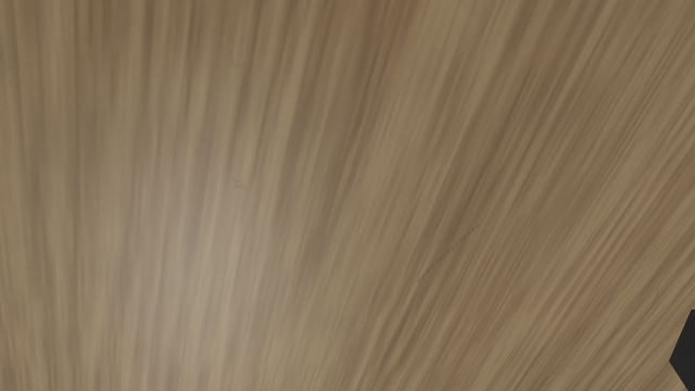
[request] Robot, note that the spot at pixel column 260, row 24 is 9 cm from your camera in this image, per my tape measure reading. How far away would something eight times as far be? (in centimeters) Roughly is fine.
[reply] 72 cm
